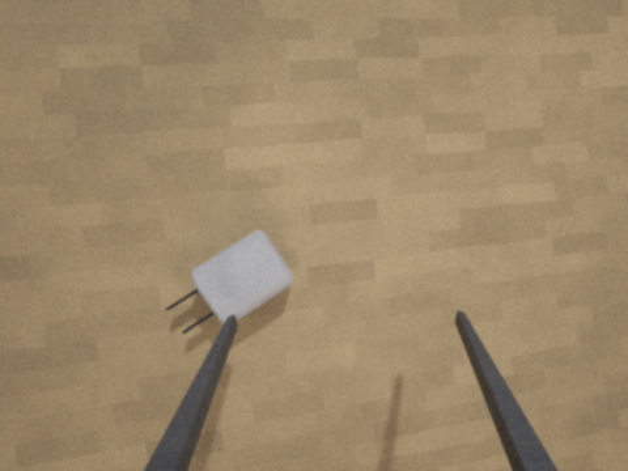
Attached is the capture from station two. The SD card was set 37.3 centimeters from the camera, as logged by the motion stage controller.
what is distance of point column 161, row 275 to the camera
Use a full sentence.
The distance between the lens and point column 161, row 275 is 16.8 centimeters.

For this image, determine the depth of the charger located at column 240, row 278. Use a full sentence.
The camera sees the charger located at column 240, row 278 at a depth of 14.5 centimeters.

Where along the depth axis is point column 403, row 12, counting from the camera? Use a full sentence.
Relative to the camera, point column 403, row 12 sits at a depth of 17.4 centimeters.

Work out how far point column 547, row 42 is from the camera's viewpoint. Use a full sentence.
The camera is separated from point column 547, row 42 by 17.8 centimeters.

